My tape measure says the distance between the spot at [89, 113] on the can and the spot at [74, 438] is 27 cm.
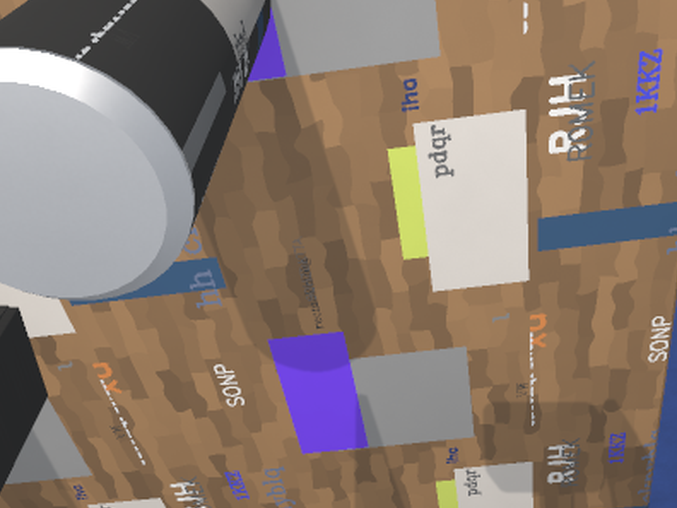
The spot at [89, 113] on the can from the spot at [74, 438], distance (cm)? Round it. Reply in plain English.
27 cm
